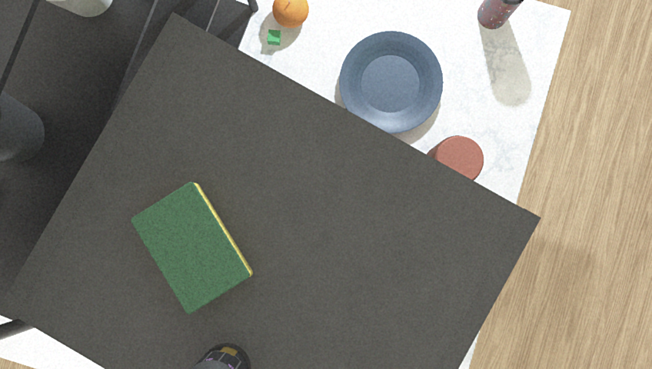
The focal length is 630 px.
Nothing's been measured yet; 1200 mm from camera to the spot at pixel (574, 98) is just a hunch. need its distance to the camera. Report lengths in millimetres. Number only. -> 1829
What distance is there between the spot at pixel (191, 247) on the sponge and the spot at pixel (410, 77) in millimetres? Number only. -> 661
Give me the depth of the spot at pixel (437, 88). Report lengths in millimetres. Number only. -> 1088
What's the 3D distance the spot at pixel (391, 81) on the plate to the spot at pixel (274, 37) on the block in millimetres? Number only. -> 218
